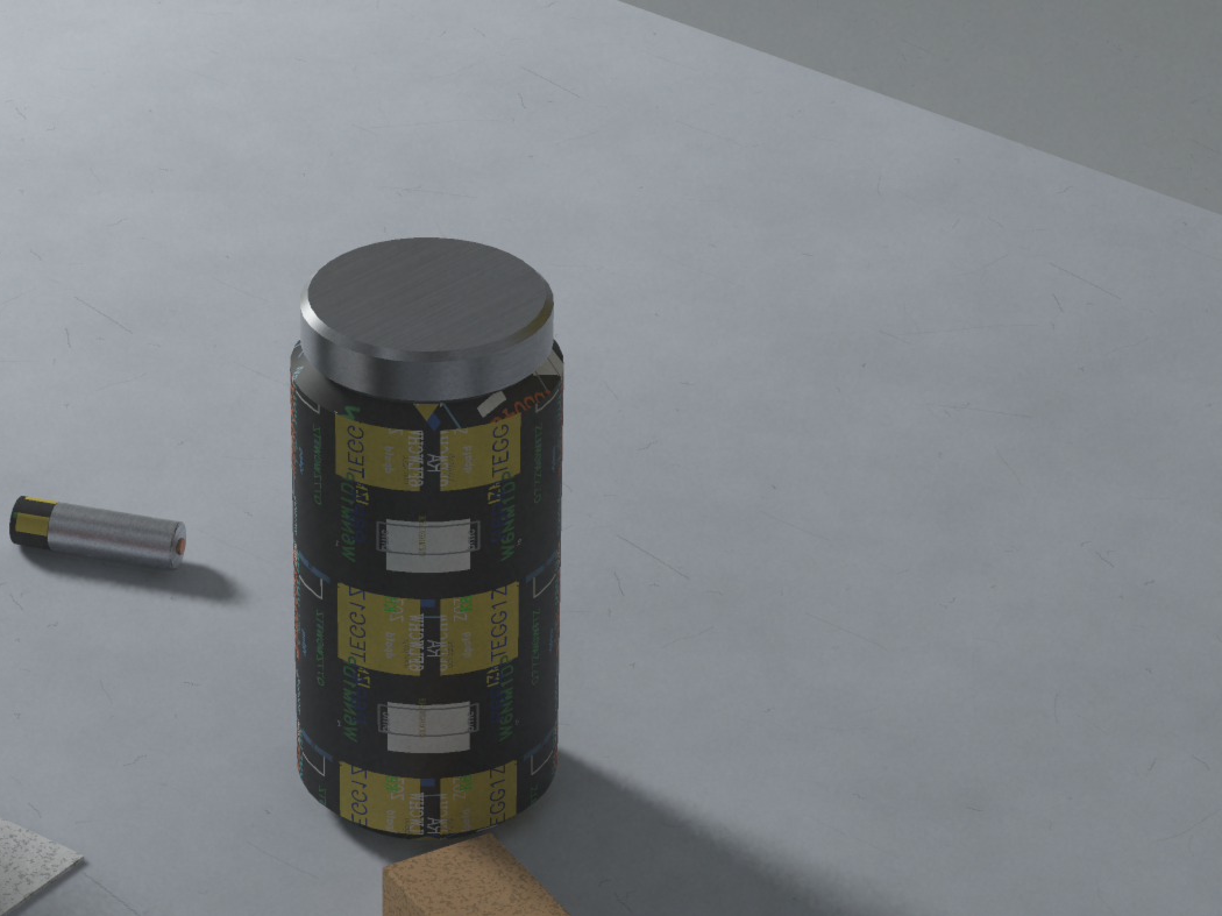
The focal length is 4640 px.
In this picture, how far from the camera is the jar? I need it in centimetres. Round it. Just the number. 117
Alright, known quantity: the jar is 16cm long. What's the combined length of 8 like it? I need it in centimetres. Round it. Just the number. 128
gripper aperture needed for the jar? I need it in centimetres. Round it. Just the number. 7
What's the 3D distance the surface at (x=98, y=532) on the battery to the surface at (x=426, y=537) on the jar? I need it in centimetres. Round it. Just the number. 19
